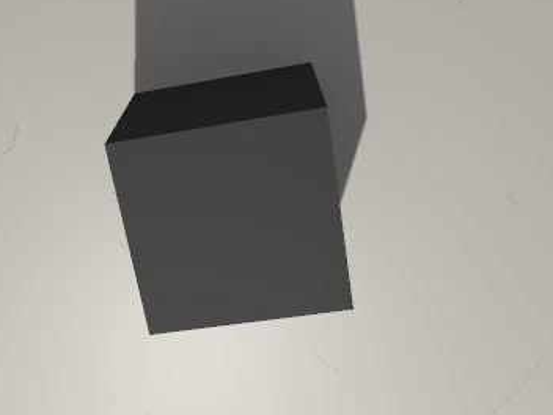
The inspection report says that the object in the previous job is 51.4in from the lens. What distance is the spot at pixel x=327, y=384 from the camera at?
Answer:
10.7in
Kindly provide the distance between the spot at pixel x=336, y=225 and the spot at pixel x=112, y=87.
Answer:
3.3in
